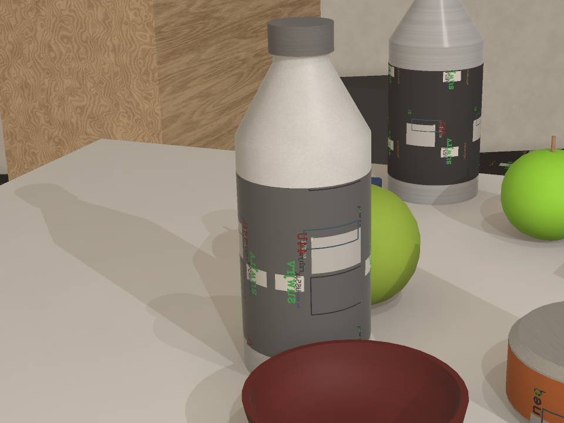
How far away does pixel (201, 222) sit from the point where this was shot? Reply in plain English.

Seen from the camera, pixel (201, 222) lies at a depth of 694 millimeters.

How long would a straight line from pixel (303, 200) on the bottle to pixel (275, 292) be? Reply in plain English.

Measured in 3D, the distance from pixel (303, 200) on the bottle to pixel (275, 292) is 48 millimeters.

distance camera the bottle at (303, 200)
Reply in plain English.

The scene depth at the bottle at (303, 200) is 438 millimeters.

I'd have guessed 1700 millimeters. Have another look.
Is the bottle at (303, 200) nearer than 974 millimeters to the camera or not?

Yep

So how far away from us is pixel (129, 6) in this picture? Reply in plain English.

The distance from the camera to pixel (129, 6) is 1582 millimeters.

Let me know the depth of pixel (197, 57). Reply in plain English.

The distance from the camera to pixel (197, 57) is 1720 millimeters.

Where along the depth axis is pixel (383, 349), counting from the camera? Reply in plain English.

Seen from the camera, pixel (383, 349) lies at a depth of 453 millimeters.

